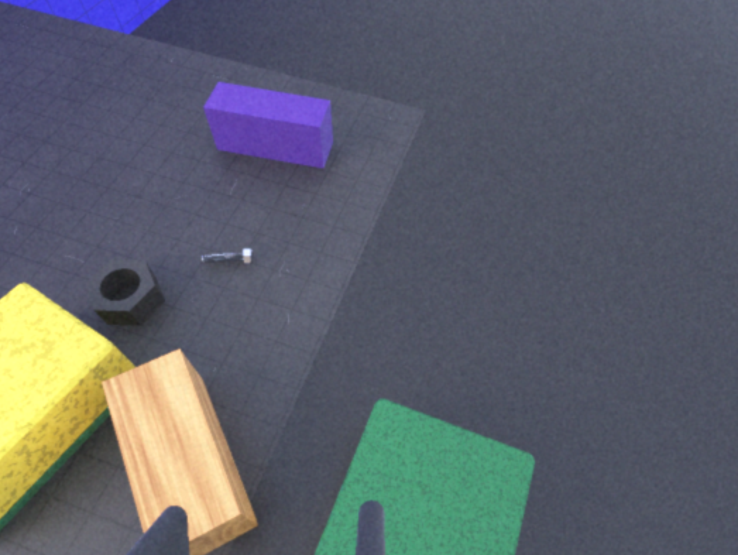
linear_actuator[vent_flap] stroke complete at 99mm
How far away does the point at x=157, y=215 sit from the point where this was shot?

322mm.

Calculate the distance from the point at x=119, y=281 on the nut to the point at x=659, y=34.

475mm.

